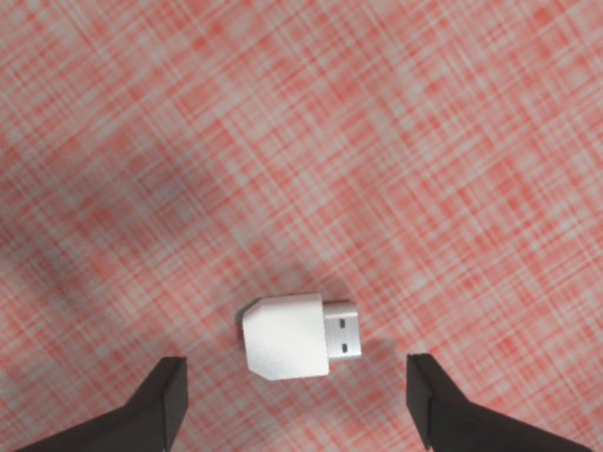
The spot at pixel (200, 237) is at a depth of 0.167 m.
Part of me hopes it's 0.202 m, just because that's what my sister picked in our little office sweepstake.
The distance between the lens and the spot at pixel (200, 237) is 0.167 m.
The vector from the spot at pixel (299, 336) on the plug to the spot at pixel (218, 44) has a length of 0.09 m.
